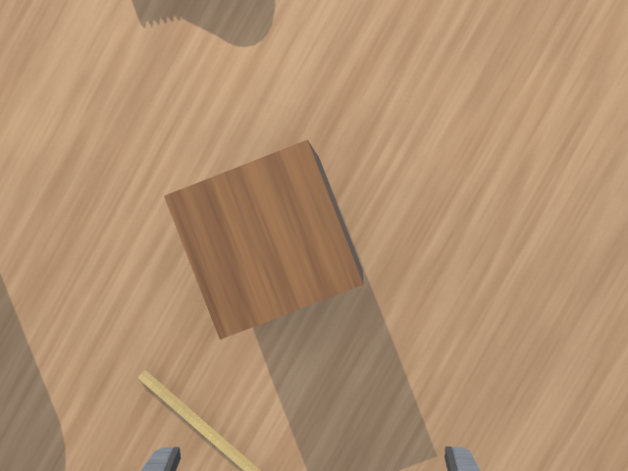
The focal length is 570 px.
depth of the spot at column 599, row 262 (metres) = 0.22
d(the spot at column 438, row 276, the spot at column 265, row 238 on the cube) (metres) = 0.08
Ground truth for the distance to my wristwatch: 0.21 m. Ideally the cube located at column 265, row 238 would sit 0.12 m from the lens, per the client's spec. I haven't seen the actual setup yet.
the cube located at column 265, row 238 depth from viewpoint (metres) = 0.18
